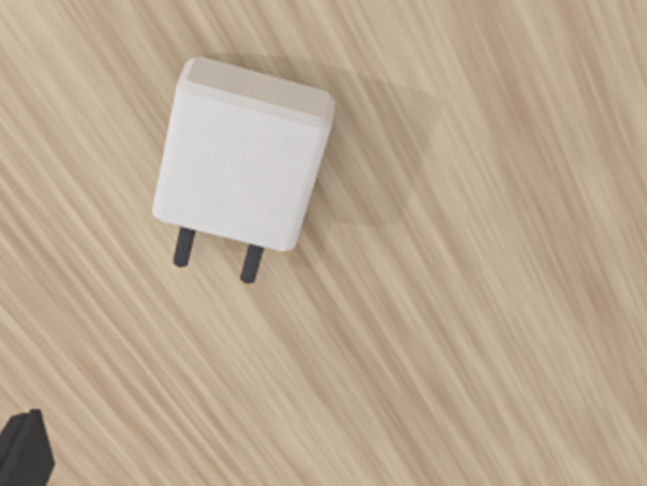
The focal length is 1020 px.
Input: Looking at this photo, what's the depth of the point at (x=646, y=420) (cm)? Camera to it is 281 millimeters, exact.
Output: 28.1
